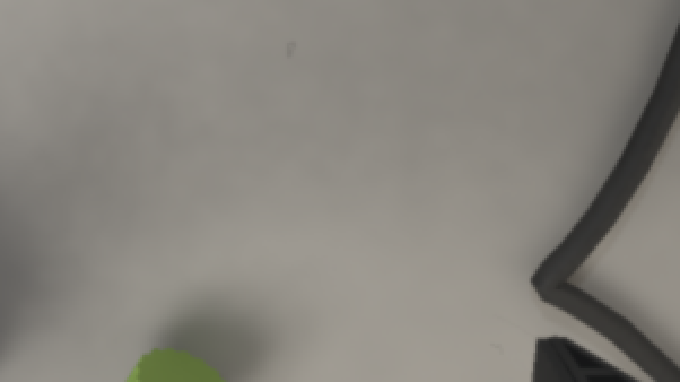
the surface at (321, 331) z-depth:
6.3in
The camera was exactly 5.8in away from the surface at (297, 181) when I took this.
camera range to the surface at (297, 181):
5.8in
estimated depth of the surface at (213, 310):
6.2in
